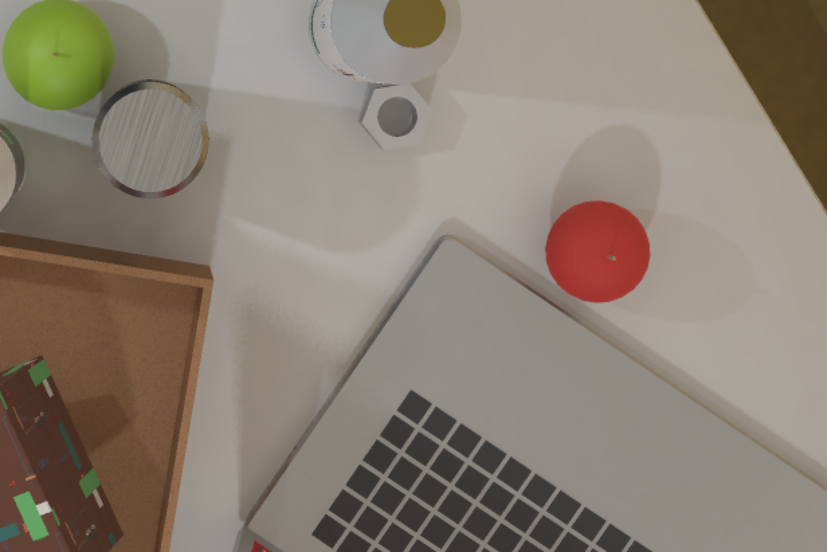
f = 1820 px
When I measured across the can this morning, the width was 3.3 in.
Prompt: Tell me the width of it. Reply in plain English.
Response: 3.3 in wide.

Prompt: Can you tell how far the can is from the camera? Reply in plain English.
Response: 51.9 in from the camera.

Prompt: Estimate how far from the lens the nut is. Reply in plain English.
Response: The camera is 57 in from the nut.

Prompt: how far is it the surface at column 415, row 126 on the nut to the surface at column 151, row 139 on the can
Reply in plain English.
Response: I get 9.8 in.

